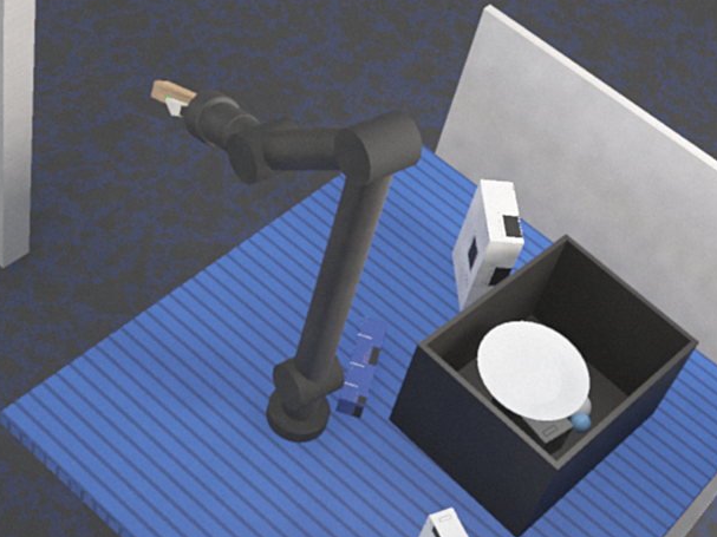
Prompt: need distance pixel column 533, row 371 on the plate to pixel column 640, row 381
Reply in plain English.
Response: They're about 27 centimetres apart.

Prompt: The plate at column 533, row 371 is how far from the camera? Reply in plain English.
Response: 229 centimetres, roughly.

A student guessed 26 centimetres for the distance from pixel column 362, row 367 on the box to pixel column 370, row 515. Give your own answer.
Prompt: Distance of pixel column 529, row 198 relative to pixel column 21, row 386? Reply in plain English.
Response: About 125 centimetres apart.

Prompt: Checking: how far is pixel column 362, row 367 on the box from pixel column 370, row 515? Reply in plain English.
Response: roughly 27 centimetres

